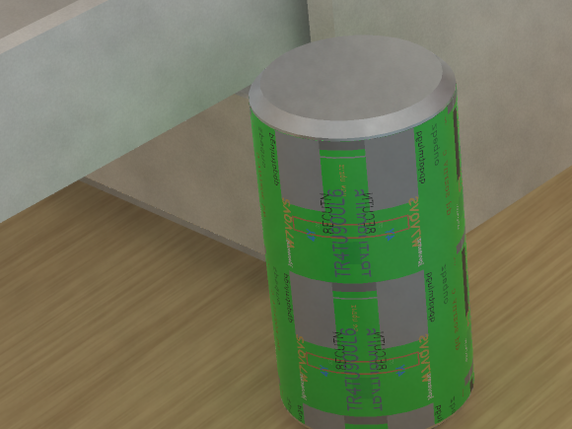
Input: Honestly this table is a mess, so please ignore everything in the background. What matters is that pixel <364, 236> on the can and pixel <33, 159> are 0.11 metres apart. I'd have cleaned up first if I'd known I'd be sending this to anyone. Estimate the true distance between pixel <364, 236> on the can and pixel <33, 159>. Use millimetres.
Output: 110 millimetres
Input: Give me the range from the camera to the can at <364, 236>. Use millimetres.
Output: 820 millimetres
